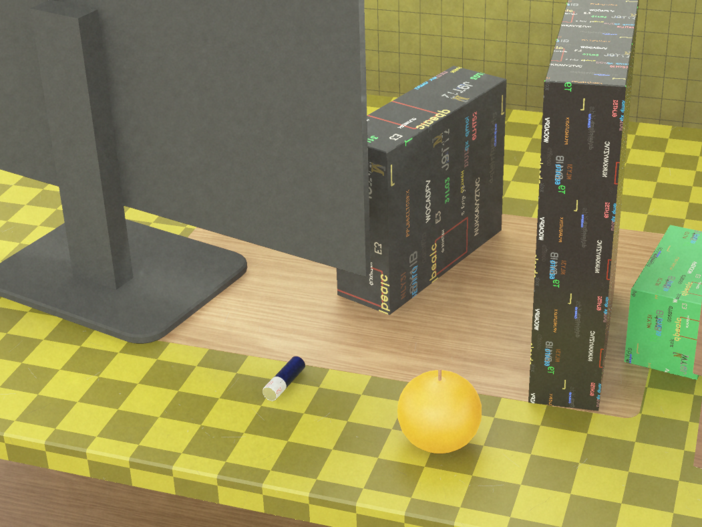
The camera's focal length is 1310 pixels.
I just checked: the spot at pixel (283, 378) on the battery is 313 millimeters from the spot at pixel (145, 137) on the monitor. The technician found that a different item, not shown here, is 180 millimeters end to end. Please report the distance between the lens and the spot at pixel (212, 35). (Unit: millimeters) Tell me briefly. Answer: It's 1326 millimeters away.
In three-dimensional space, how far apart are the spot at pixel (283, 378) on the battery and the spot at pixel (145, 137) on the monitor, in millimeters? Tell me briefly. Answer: 313 millimeters
